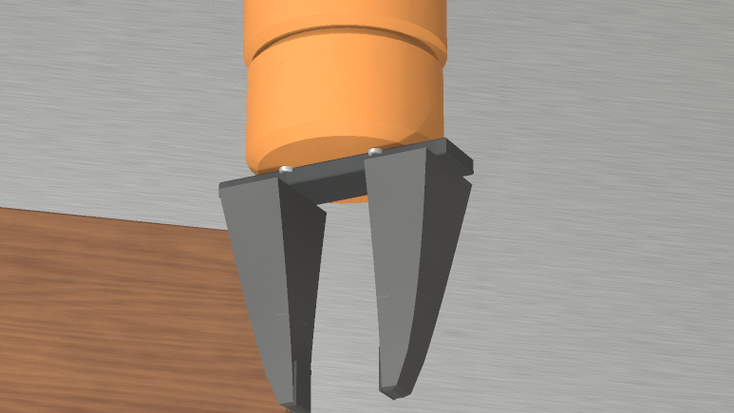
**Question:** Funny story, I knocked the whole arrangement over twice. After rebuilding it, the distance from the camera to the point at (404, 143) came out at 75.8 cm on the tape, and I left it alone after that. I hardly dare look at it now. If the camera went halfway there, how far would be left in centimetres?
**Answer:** 37.9 cm.

